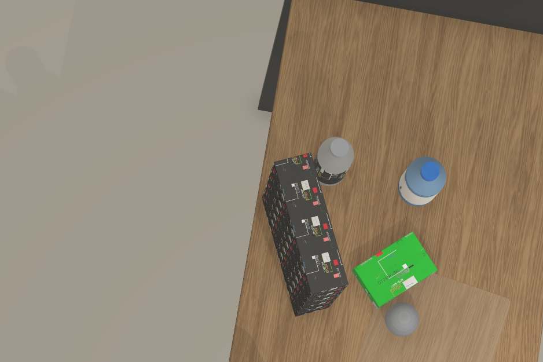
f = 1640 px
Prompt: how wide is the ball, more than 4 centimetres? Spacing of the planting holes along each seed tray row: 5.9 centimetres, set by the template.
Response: yep

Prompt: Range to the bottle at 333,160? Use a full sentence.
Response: The distance between the lens and the bottle at 333,160 is 266 centimetres.

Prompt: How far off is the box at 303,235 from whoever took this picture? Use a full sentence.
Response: The camera is separated from the box at 303,235 by 248 centimetres.

